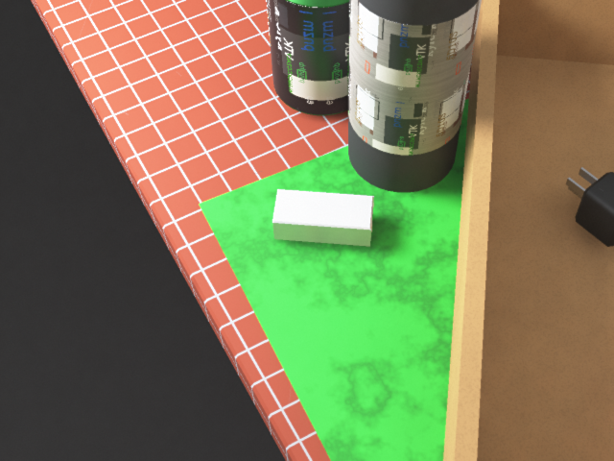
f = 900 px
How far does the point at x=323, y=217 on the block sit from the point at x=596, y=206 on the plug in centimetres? Around 17.1 centimeters.
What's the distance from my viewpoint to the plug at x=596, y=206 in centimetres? Around 56.4 centimeters.
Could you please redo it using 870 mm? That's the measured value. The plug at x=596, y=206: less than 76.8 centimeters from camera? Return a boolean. False
